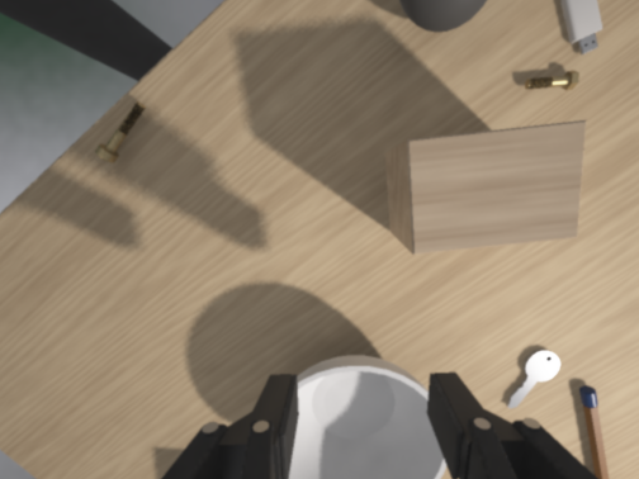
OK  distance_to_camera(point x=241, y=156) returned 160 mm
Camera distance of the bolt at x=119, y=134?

Approx. 156 mm.

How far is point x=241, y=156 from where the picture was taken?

160 mm.

